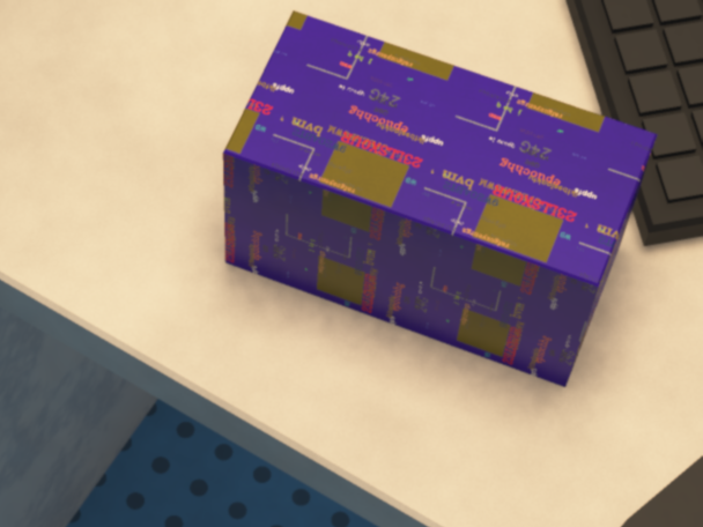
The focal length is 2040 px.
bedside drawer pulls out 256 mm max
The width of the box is 132 mm.
